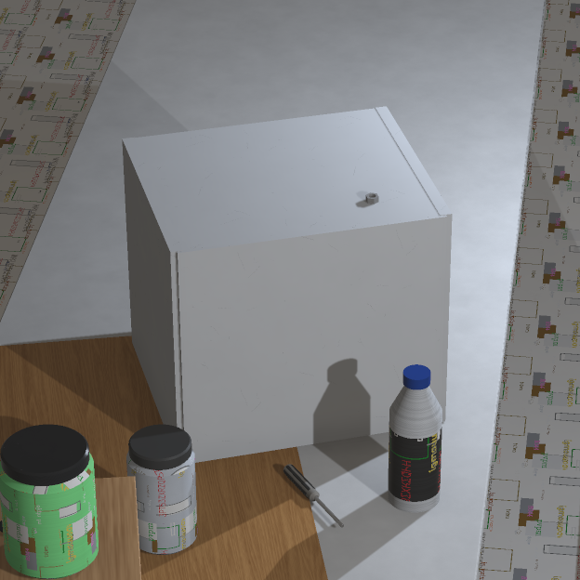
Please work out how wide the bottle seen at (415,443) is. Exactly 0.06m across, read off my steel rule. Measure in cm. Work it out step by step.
Real span = 6.0 cm (from the question)
So the width is 6.0 cm.
